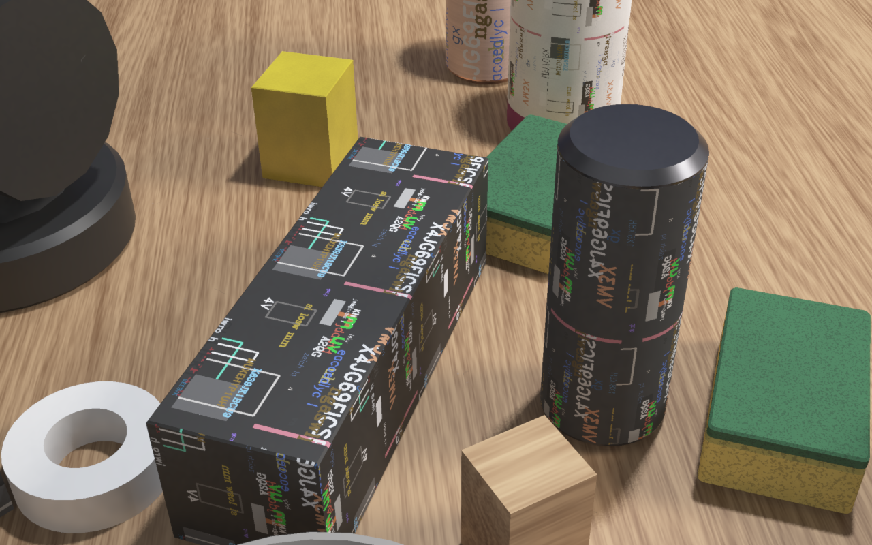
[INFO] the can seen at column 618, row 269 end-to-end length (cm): 13.8
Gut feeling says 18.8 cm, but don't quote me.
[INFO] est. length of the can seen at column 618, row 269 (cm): 13.8
